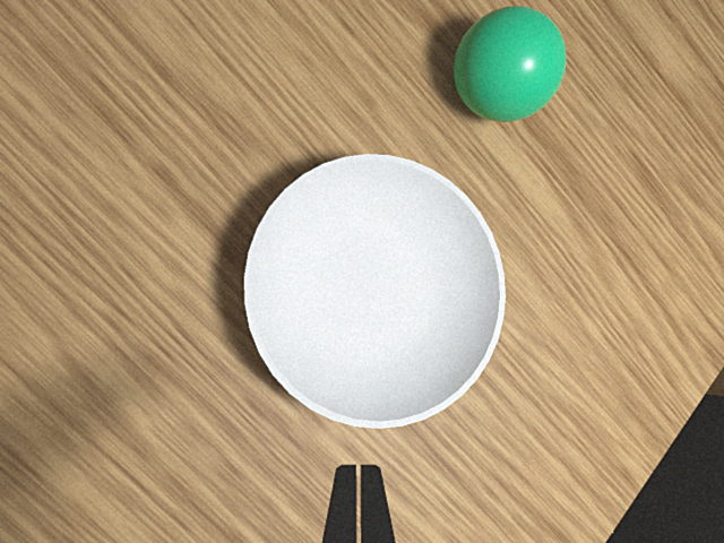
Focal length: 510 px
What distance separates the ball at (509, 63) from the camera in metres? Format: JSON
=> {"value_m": 0.242}
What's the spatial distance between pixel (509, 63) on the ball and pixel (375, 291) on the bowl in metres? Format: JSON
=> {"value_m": 0.128}
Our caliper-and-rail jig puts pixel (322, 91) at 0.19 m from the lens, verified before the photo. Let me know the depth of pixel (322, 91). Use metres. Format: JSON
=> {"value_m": 0.19}
